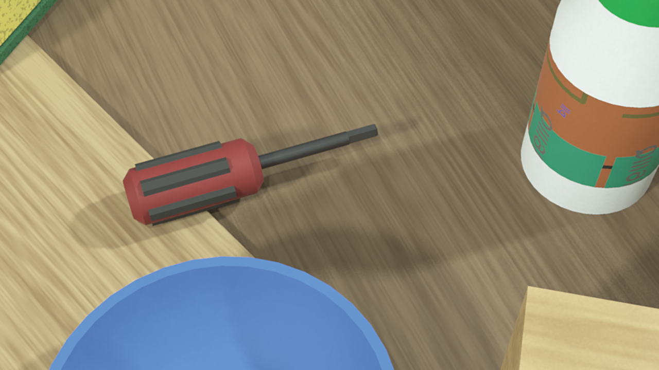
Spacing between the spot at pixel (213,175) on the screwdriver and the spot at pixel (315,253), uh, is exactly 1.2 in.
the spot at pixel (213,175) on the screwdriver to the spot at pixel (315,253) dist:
1.2 in
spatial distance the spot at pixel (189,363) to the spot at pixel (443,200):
2.9 in
